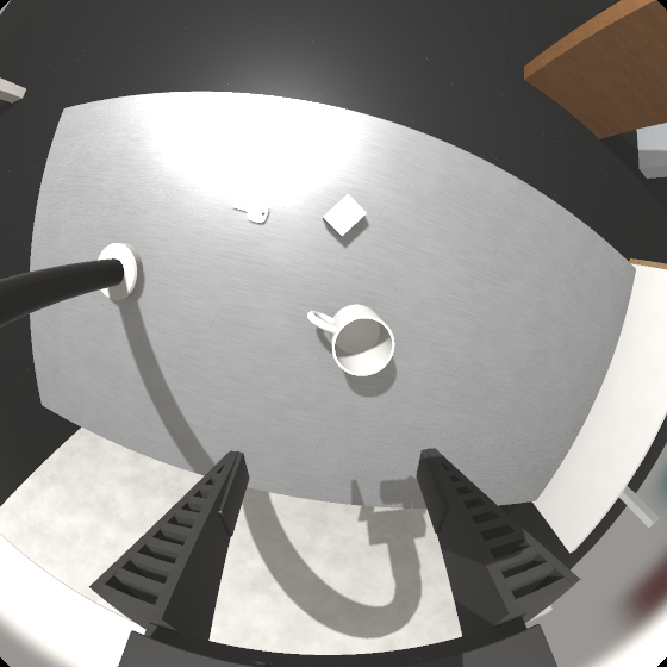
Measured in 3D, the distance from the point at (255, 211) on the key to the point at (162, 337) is 238 mm.
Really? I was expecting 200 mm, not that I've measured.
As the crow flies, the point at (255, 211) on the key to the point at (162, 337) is 238 mm.
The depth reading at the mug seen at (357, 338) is 408 mm.
